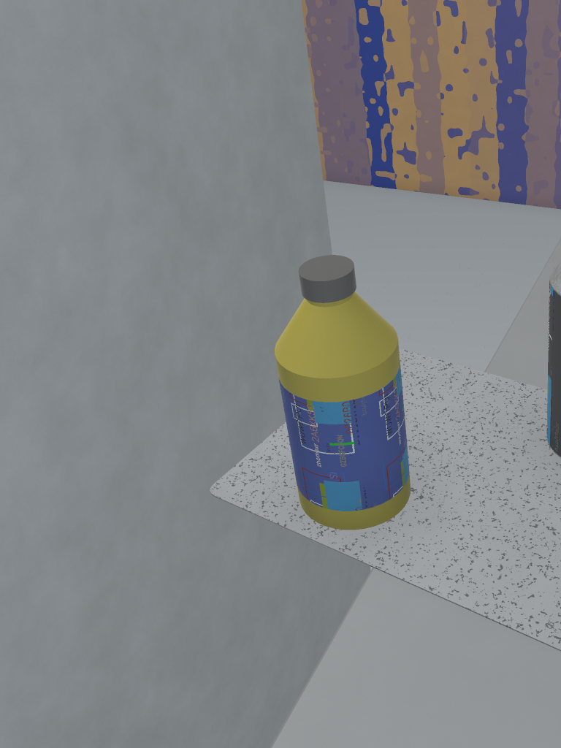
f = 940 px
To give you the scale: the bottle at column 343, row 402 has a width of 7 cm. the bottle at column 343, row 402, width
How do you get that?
Physical span = 7.0 cm (from the question)
No estimate is needed, so the answer is 7.0 cm.
